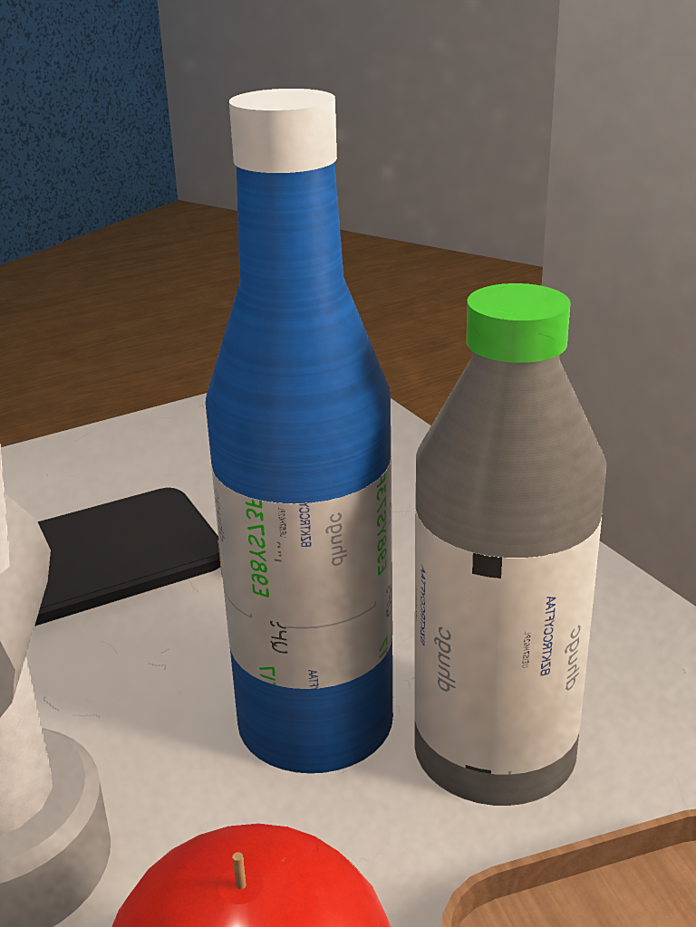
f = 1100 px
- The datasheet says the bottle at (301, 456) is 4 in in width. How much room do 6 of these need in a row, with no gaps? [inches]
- 24 in
